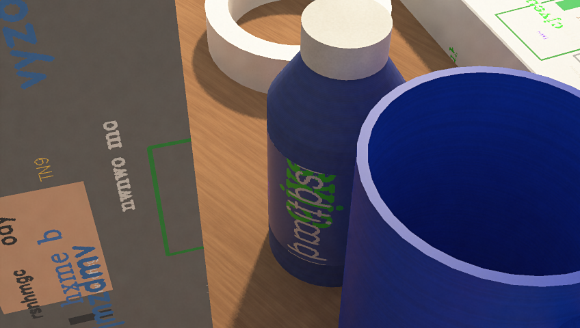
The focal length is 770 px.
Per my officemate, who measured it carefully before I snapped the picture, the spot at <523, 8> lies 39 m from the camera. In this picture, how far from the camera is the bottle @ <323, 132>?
Close to 25.8 cm.
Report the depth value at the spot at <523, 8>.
It looks closer to 38.8 cm, so I'd double-check that 39 m.
